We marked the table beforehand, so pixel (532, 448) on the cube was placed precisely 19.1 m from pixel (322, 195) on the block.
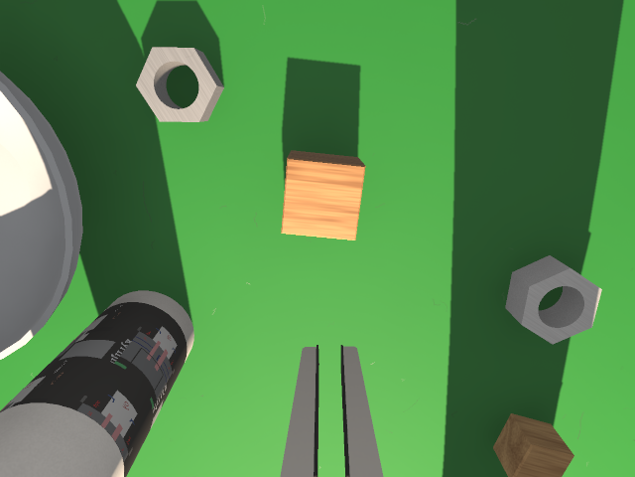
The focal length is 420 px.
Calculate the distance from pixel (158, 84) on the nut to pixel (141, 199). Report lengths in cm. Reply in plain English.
Looks like 6.1 cm.
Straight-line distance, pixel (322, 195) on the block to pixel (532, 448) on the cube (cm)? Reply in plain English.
I think there's been a mix-up: it looks like 19.1 cm, not 19.1 m.
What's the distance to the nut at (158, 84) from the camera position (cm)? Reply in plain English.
That's 19.9 cm.
